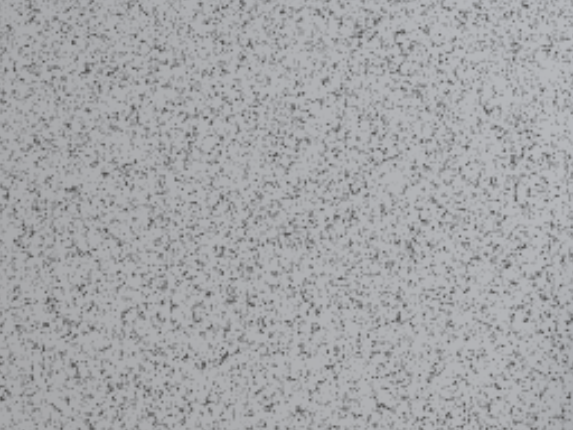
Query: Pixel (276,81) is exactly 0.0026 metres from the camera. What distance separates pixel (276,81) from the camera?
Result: It looks closer to 0.376 metres, so I'd double-check that 0.0026 metres.
